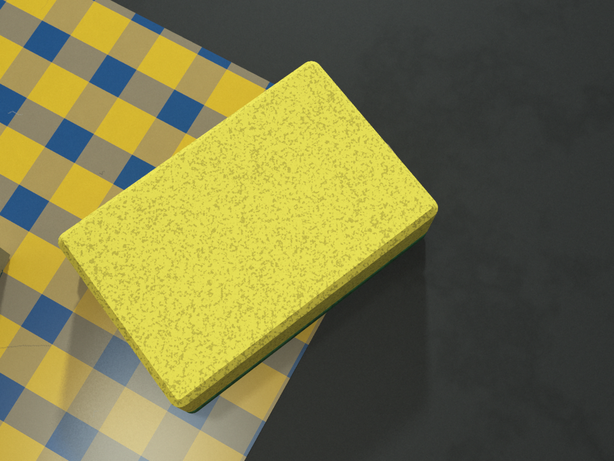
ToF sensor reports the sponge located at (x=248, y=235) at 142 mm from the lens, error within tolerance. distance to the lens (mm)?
142 mm

